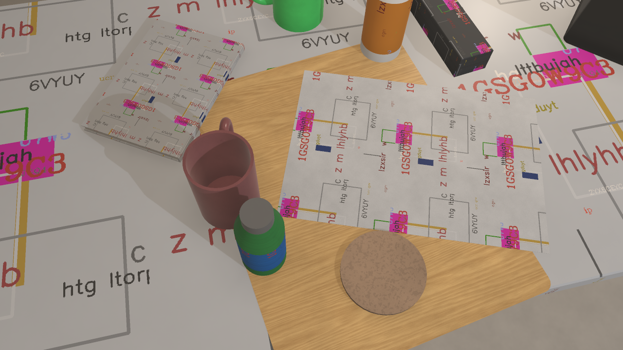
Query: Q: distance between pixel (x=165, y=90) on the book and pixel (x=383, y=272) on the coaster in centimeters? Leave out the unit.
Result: 34.3
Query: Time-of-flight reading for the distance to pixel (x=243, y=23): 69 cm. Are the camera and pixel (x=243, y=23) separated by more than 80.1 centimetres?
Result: no
